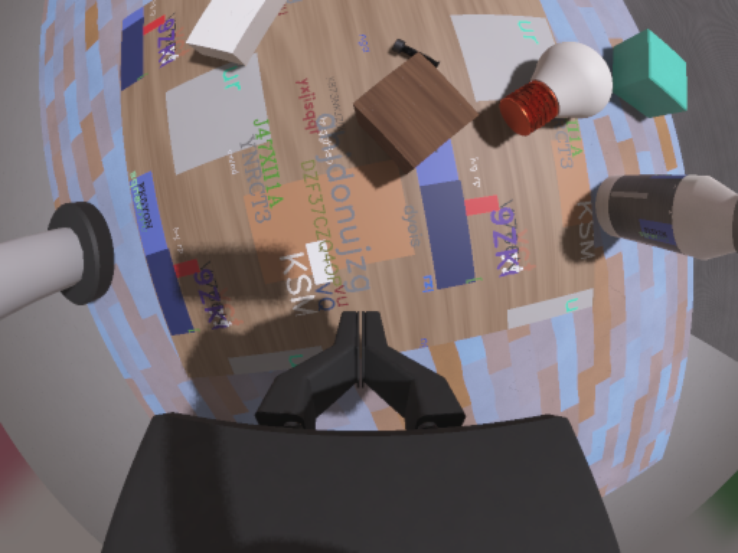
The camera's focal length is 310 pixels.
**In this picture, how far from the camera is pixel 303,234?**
approx. 192 millimetres

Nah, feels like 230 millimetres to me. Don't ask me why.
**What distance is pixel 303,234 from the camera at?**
approx. 192 millimetres

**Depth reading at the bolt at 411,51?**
approx. 155 millimetres

